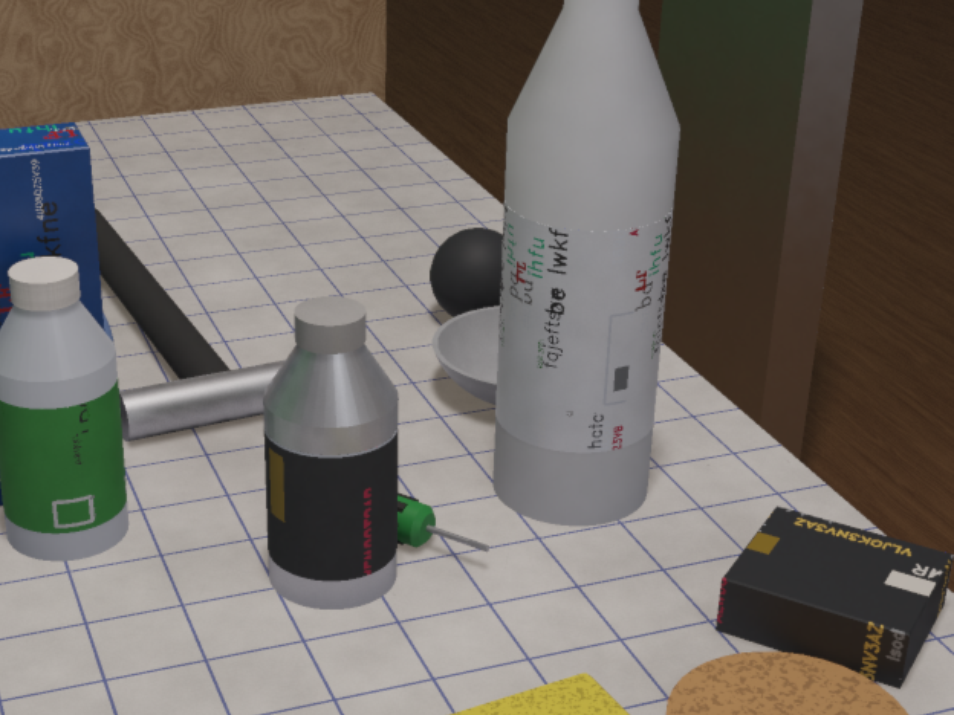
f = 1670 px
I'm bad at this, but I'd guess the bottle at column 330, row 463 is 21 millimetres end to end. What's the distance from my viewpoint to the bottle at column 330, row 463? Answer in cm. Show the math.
Actual size ≈ 13.7 cm
Opposite edges: (330, 297), (330, 608)
Size in the image = 608 - 297 = 311 px
Distance = focal length * actual size / size in the image = 1670 * 13.7 / 311 = 73.6 cm
